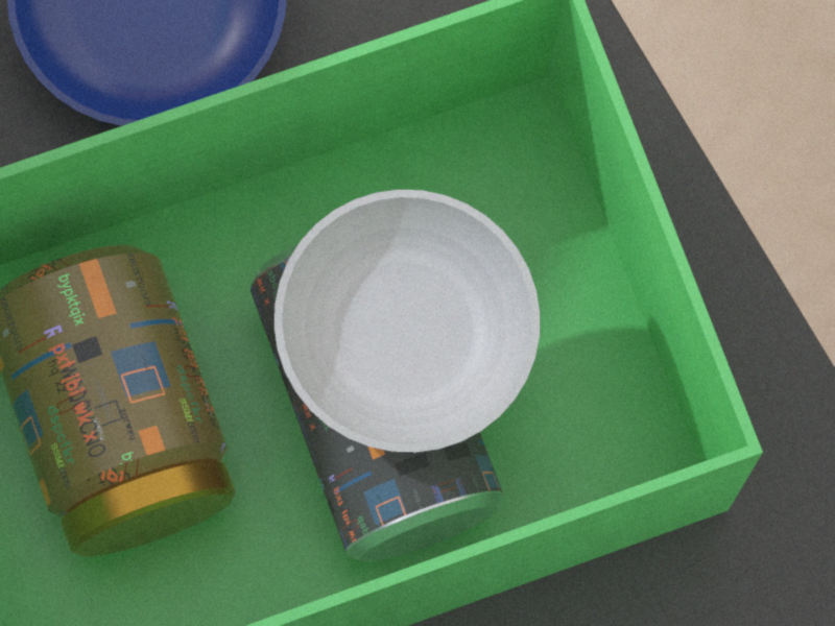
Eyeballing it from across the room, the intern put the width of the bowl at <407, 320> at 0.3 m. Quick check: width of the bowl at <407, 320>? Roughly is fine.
0.1 m
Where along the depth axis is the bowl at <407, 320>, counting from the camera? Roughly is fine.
1.4 m
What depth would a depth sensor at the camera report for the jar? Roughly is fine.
1.4 m
